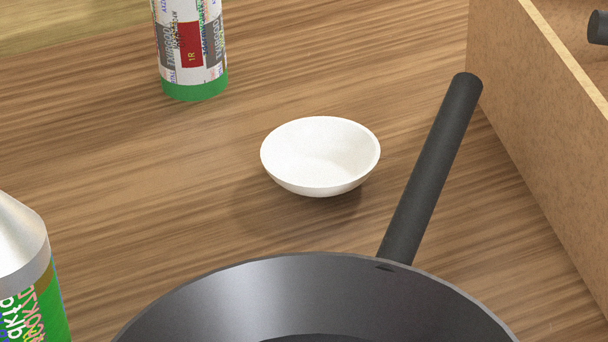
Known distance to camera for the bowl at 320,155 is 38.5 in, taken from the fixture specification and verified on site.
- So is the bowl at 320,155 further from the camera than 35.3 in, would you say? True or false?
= True
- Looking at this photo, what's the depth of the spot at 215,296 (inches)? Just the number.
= 31.1
